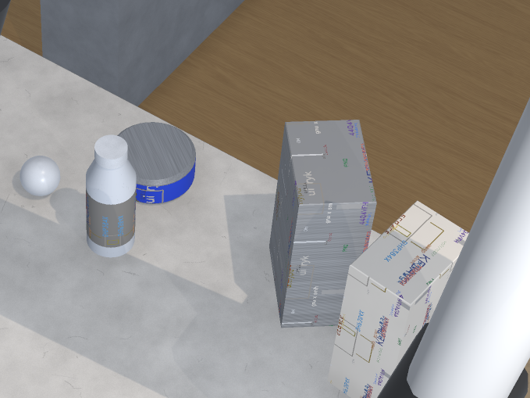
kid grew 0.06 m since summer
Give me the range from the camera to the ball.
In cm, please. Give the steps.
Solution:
Real size ≈ 3.9 cm
Opposite edges: (19, 175), (59, 175)
Size in pixels = 59 − 19 = 40 px
Focal length ≈ 1540 px
Distance = focal length × real size ÷ size in pixels = 1540 × 3.9 ÷ 40 = 150.2 cm
